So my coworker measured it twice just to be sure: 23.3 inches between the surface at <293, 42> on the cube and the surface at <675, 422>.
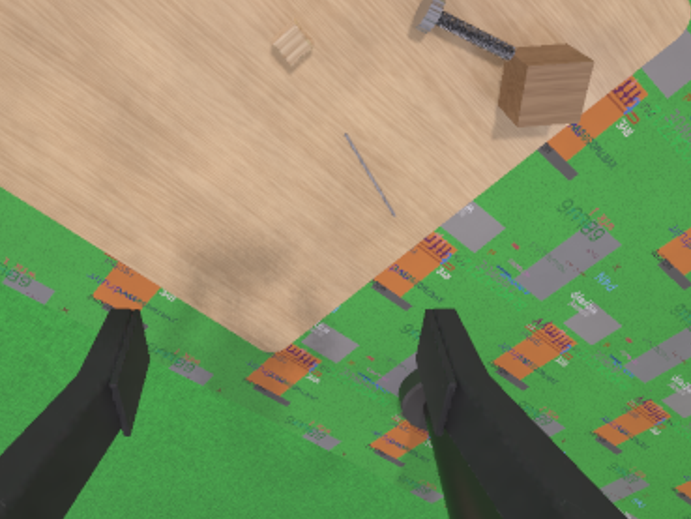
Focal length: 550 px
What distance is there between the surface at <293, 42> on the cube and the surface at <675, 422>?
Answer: 23.3 inches
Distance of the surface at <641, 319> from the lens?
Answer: roughly 21.8 inches
